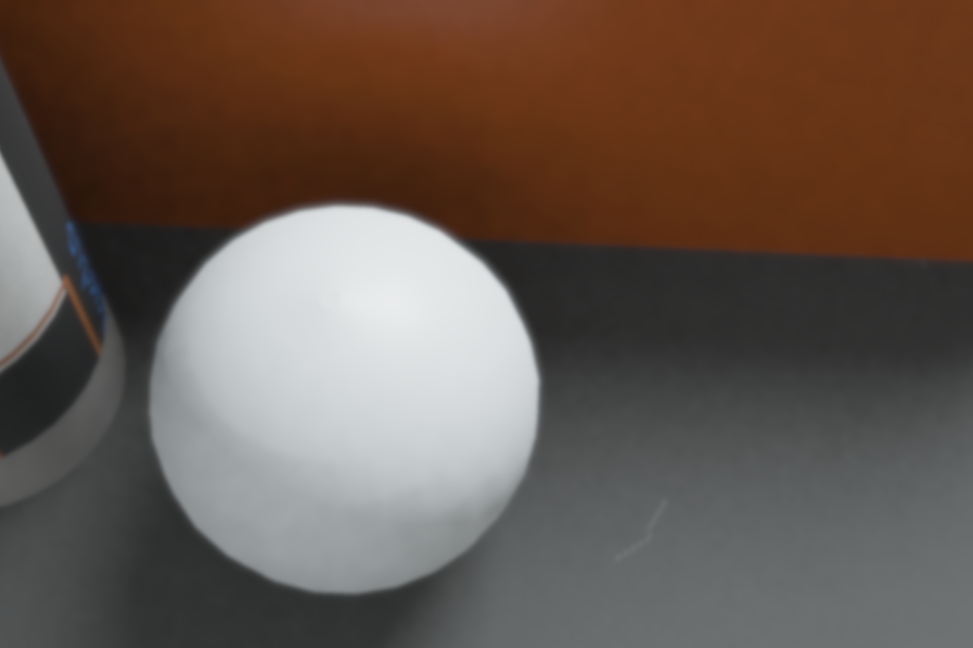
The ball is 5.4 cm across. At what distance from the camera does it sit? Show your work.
Physical size ~ 5.4 cm (from the question)
Edge pixels: (189, 285), (497, 516)
Apparent size = sqrt((497 - 189)**2 + (516 - 285)**2) = 385 px
Focal length ~ 1380 px
Distance = focal length * physical size / apparent size = 1380 * 5.4 / 385 = 19.4 cm
